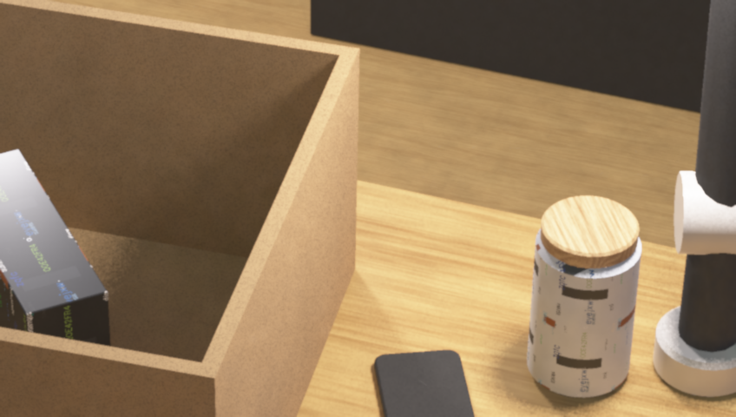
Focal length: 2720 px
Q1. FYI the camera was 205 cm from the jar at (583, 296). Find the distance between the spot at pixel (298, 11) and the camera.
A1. 380 cm

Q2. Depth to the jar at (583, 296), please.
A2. 205 cm

